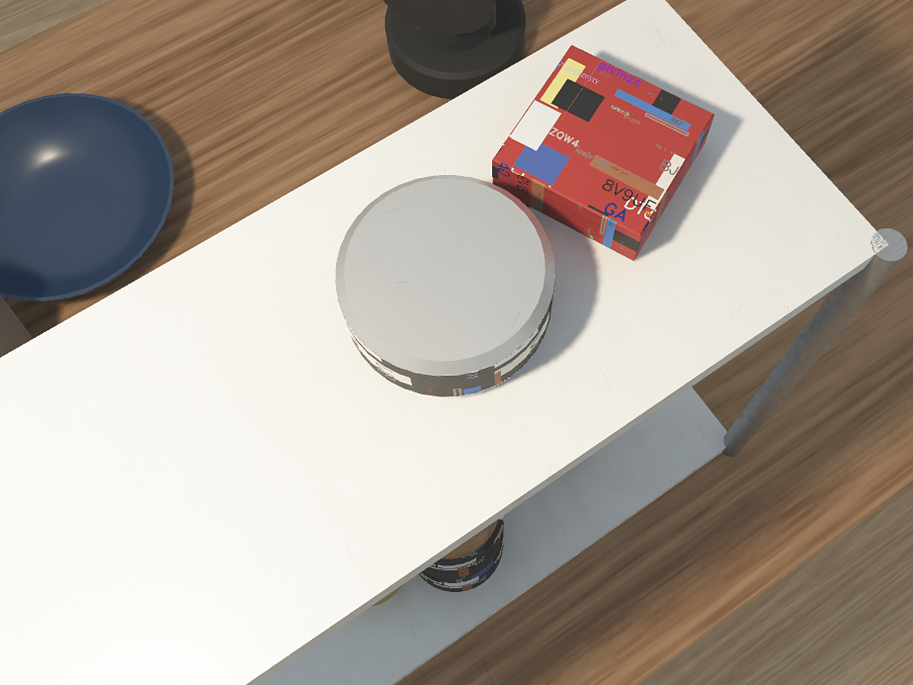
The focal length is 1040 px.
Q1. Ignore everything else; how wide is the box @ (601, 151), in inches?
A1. approx. 2.8 inches

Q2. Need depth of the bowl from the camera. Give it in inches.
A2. approx. 32.1 inches

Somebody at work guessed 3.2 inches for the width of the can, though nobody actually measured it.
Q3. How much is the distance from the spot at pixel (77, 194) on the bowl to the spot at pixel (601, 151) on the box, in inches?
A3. approx. 21.2 inches

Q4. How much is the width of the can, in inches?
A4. approx. 3.3 inches

